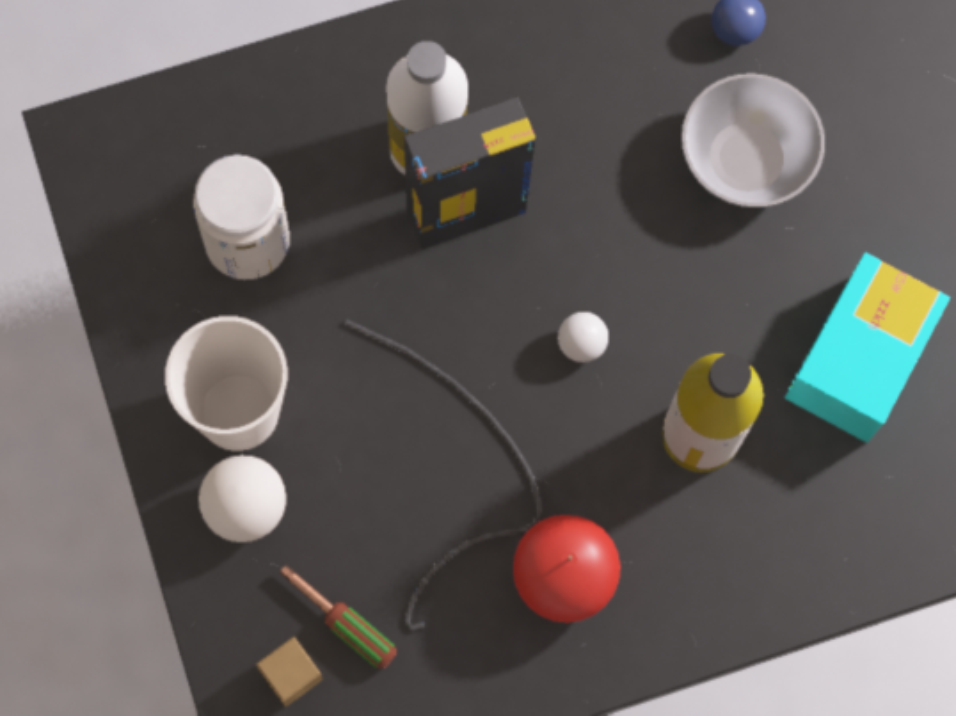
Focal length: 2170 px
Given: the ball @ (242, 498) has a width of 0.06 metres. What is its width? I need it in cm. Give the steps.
True size ~ 6.0 cm (from the question)
Answer: 6.0 cm
